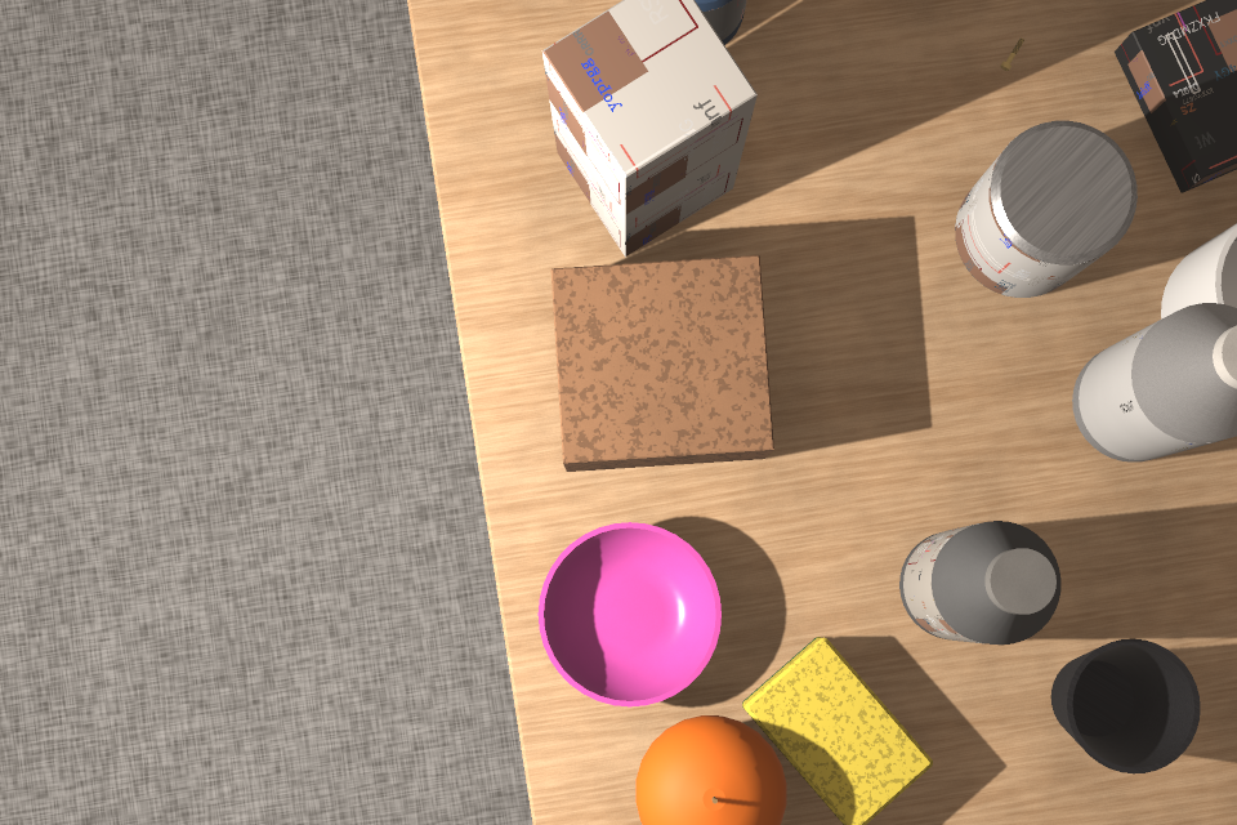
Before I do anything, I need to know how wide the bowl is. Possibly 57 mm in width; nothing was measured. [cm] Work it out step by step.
Distance: about 99.4 cm
Edge pixels: (539, 614), (720, 614)
Apparent span = 720 - 539 = 181 px
Focal length: about 1850 px
True span = distance * apparent span / focal length = 99.4 * 181 / 1850 = 9.7 cm
